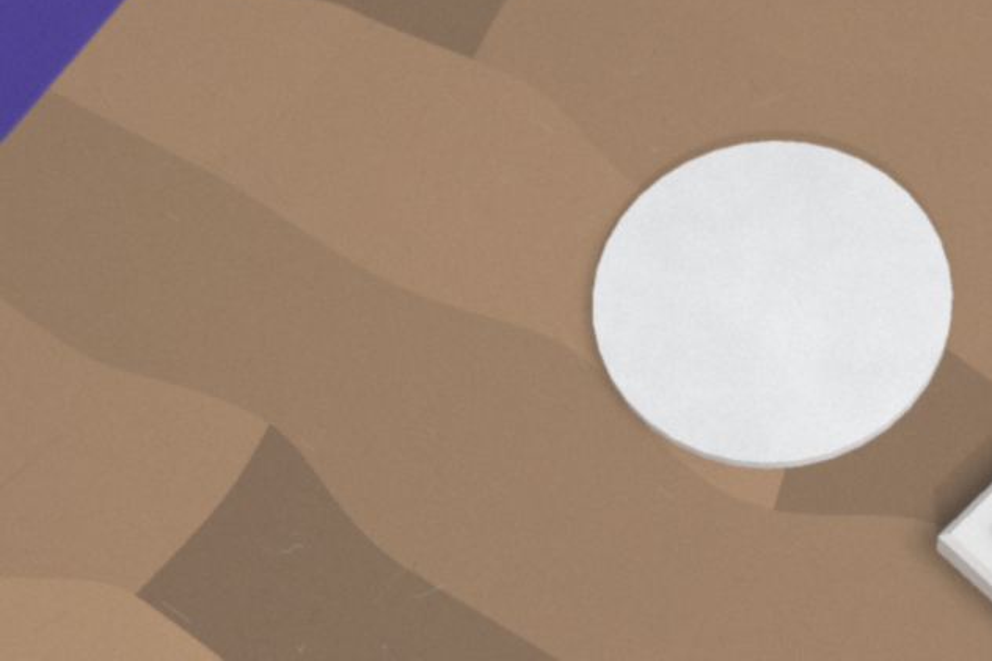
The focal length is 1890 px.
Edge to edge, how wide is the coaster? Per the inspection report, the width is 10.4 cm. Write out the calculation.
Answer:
Physical size: about 10.4 cm (your figure)
Answer: 10.4 cm
